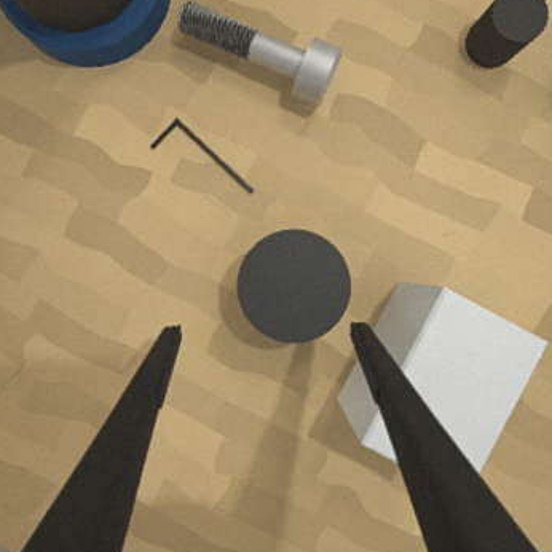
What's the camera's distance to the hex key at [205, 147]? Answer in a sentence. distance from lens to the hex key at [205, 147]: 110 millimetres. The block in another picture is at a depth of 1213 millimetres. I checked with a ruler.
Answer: That's given as 110 millimetres.
